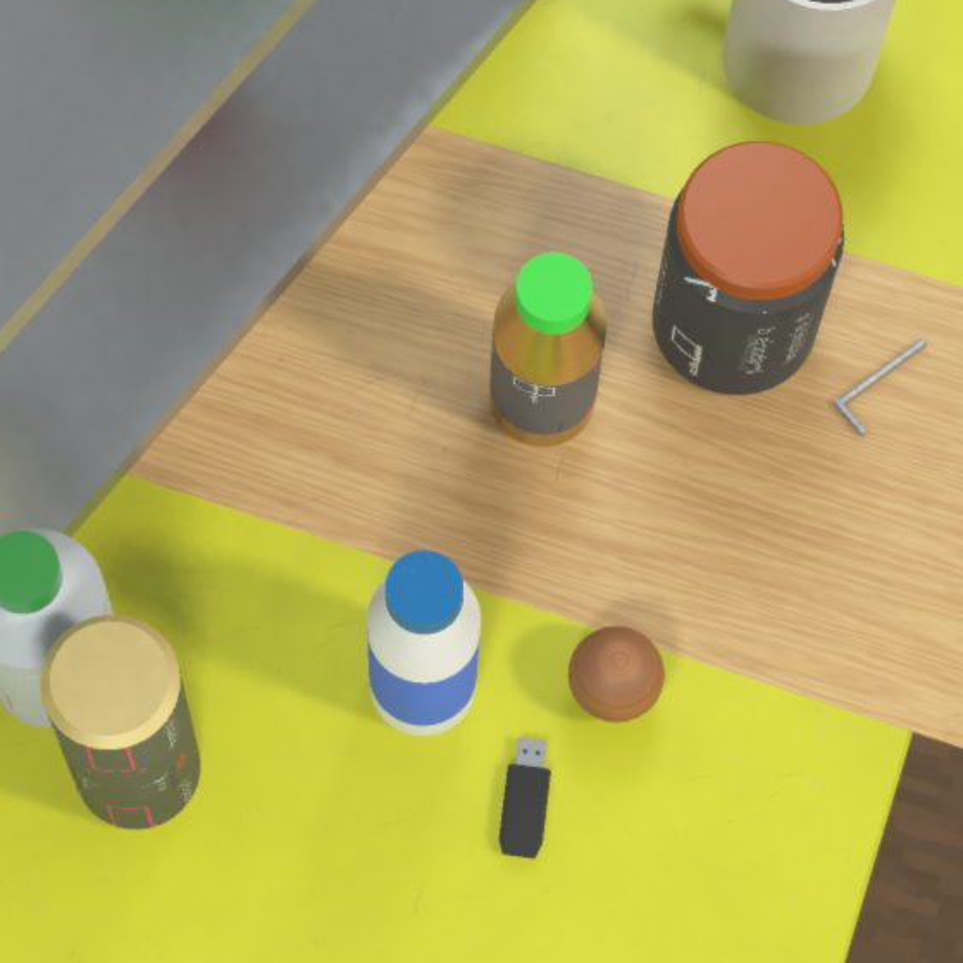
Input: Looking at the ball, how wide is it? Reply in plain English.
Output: Probably around 1.5 inches.
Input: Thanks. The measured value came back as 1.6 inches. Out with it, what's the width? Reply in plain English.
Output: The answer is 1.6 inches.
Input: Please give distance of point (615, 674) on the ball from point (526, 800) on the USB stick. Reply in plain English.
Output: I get 2.7 inches.
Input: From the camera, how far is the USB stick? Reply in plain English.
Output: 52.4 inches from the camera.
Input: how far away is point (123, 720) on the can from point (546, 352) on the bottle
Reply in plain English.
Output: I get 9.8 inches.
